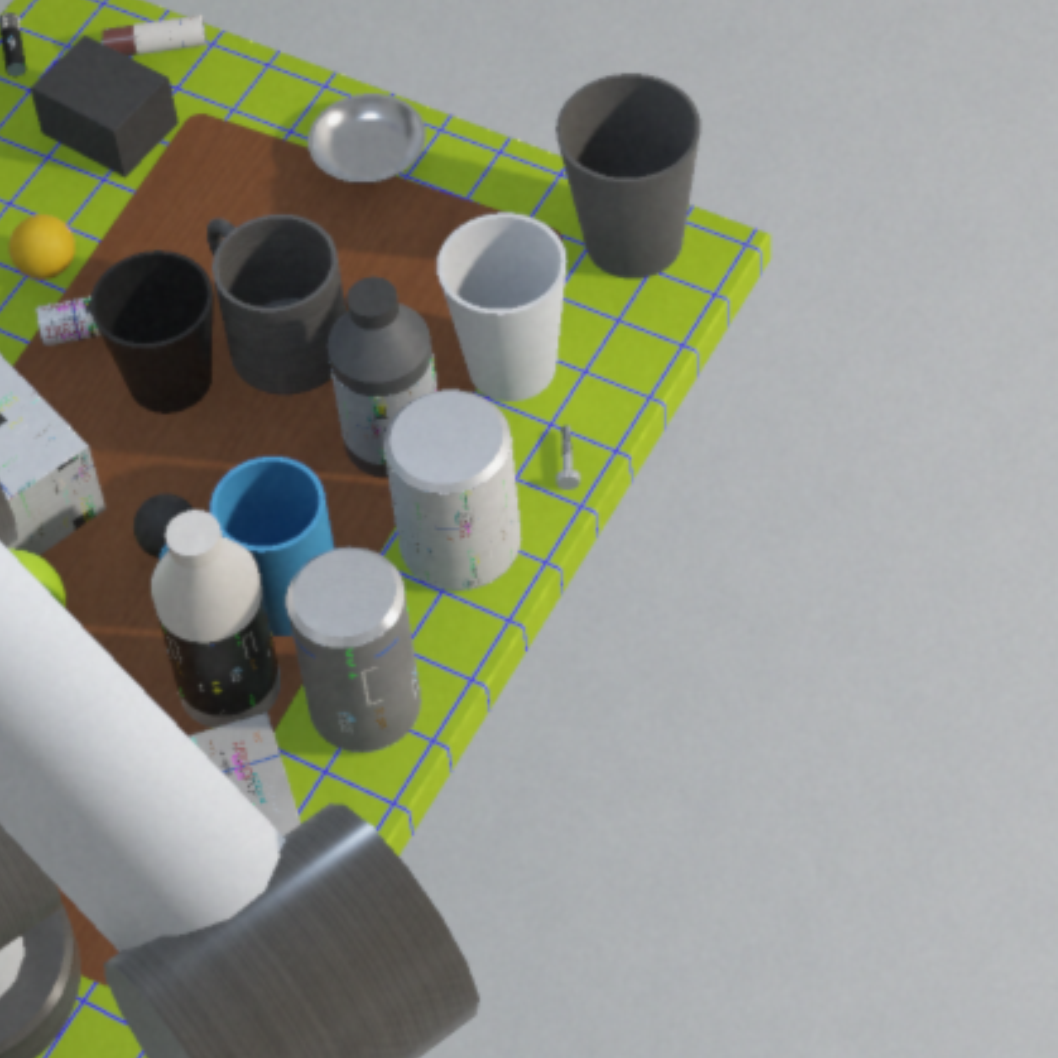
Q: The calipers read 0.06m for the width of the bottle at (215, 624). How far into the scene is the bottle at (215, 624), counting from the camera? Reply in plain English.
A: The camera is 1.84m from the bottle at (215, 624).
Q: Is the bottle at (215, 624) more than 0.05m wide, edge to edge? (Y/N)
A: Y
